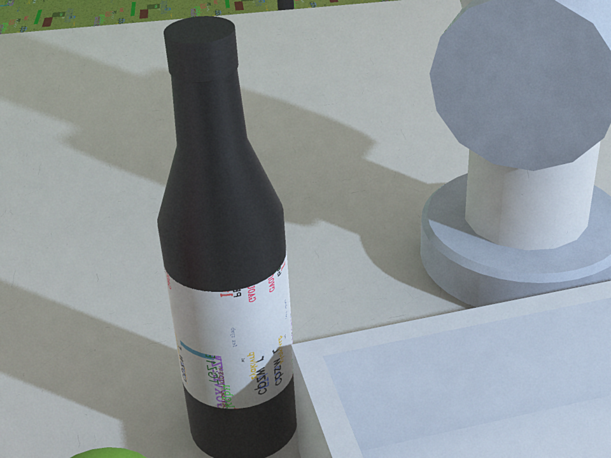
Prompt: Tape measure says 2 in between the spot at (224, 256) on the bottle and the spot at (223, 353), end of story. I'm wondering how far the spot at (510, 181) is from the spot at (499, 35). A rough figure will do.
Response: 3 in.

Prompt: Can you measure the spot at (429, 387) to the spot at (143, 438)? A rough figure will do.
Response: 6 in.

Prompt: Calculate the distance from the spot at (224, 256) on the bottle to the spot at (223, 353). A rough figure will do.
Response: 2 in.

